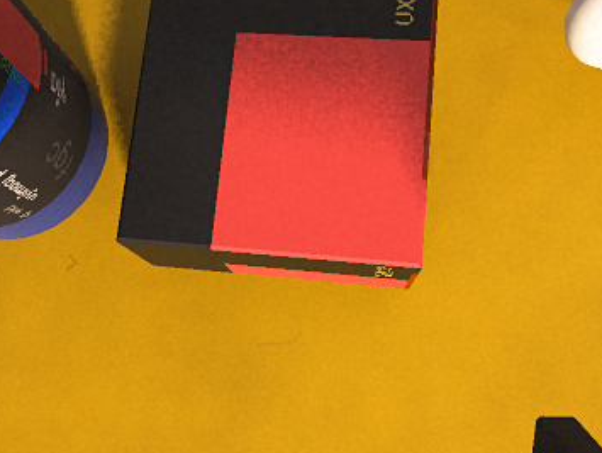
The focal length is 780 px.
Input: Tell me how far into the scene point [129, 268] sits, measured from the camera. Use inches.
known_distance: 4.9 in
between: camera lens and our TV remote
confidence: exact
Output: 7.9 in
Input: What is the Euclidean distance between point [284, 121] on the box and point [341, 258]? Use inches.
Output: 1.3 in
